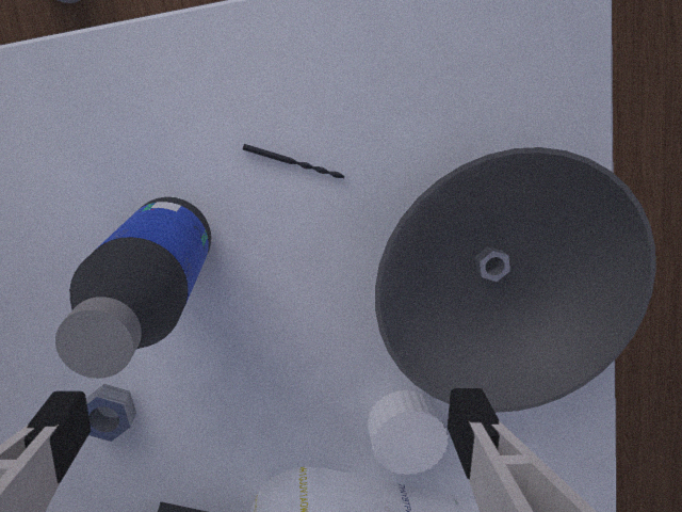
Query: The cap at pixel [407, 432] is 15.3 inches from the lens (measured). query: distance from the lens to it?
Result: 15.3 inches
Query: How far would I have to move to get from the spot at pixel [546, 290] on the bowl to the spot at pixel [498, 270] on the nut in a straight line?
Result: 1.6 inches
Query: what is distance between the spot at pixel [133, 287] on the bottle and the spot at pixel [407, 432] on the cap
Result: 9.2 inches
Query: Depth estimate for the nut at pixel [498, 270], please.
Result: 14.7 inches
